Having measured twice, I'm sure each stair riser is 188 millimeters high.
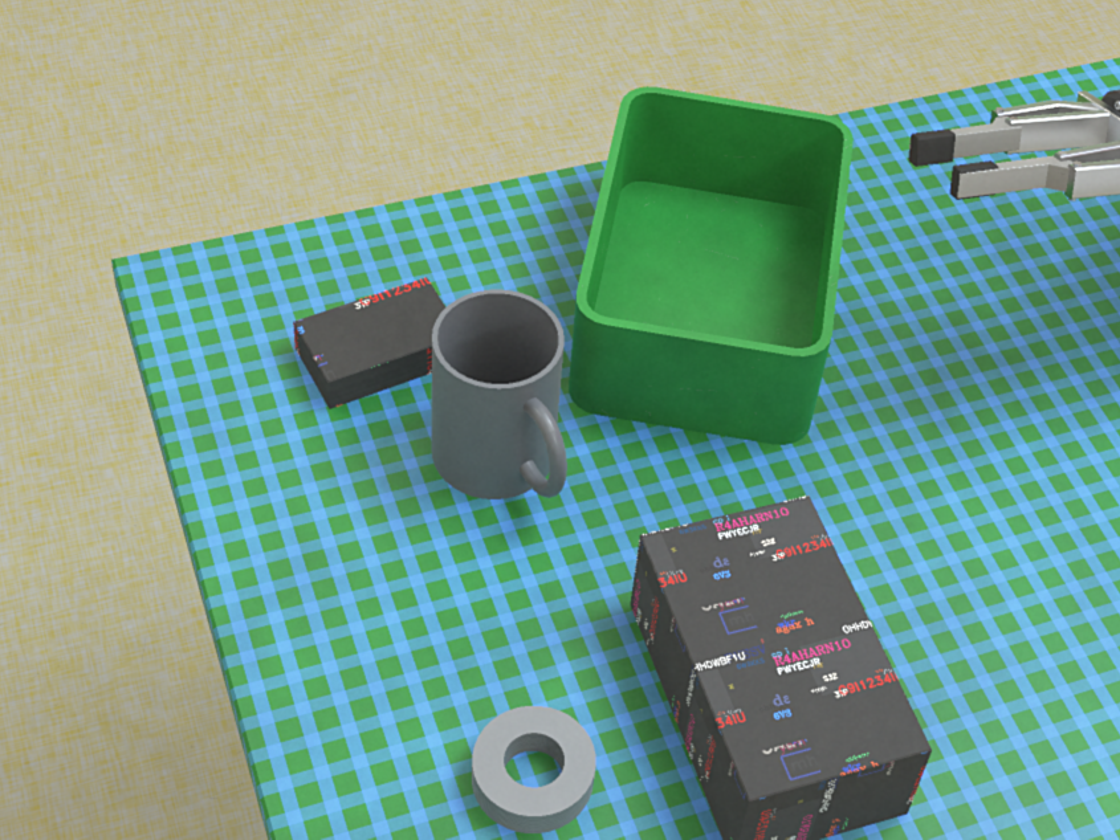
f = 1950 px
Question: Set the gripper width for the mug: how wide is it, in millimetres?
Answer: Roughly 71 millimeters

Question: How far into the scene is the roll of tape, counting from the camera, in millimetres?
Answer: Roughly 1006 millimeters

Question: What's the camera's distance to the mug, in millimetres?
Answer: Roughly 1097 millimeters

